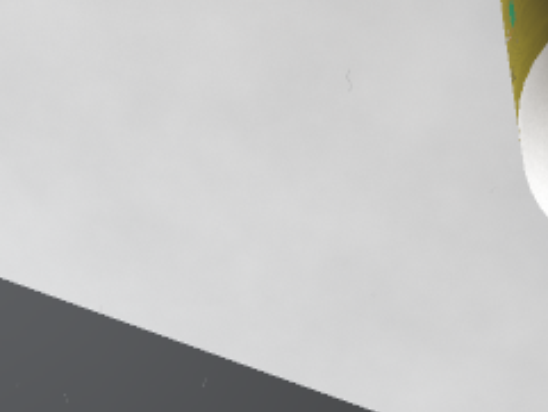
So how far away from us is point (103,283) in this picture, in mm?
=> 469
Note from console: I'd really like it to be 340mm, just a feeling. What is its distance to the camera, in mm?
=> 469
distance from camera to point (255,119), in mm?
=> 423
